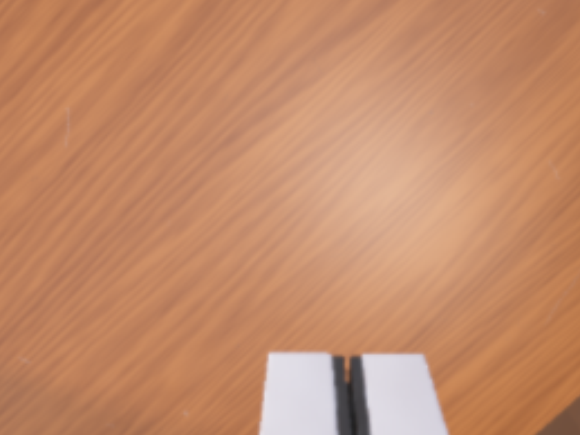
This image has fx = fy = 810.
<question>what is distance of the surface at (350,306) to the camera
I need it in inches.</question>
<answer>Somewhere near 16.5 inches.</answer>
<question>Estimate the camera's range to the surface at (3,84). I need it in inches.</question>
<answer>I'd say 13.1 inches.</answer>
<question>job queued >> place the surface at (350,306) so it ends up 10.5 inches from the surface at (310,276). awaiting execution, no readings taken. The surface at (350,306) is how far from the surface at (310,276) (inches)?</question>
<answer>I'd say 1.1 inches.</answer>
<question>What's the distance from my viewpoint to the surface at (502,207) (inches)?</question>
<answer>Close to 16.1 inches.</answer>
